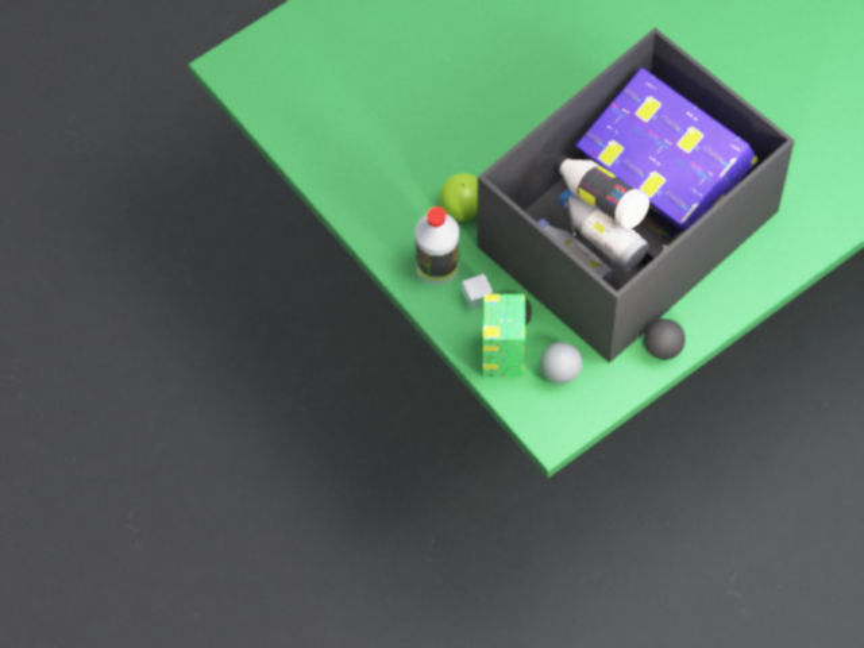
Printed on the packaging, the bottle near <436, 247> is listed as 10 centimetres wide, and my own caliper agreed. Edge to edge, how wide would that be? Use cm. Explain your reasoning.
Real span ≈ 10.0 cm (from the question)
Answer: 10.0 cm
